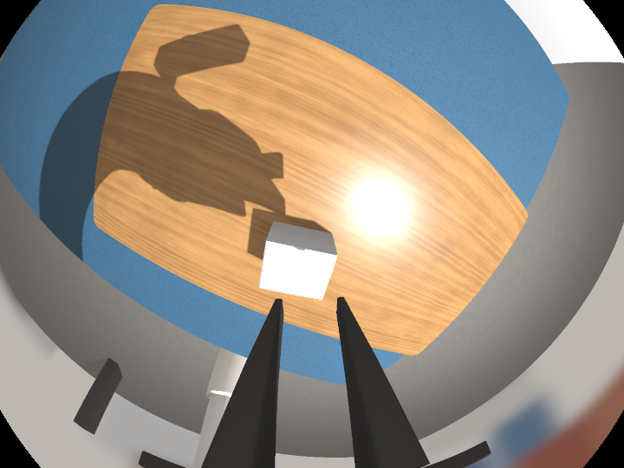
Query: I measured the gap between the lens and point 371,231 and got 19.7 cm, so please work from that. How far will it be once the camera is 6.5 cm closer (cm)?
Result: 13.2 cm
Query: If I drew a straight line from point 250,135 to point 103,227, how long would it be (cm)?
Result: 22.1 cm
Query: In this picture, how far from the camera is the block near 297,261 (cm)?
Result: 16.1 cm
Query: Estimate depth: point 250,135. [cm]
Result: 16.1 cm
